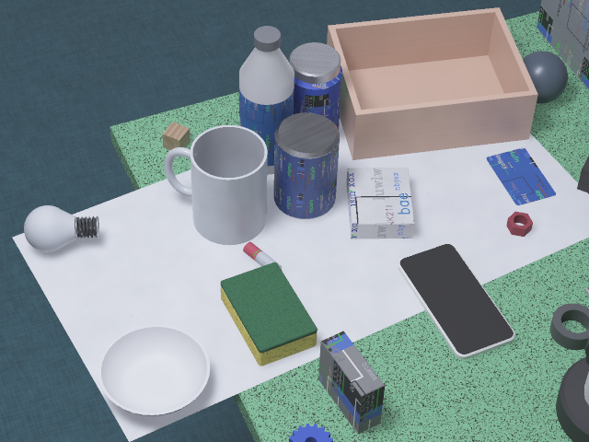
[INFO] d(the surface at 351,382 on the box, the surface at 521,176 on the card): 0.43m
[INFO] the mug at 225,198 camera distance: 1.57m
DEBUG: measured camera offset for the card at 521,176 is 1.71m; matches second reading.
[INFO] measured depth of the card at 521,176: 1.71m
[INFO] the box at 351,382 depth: 1.42m
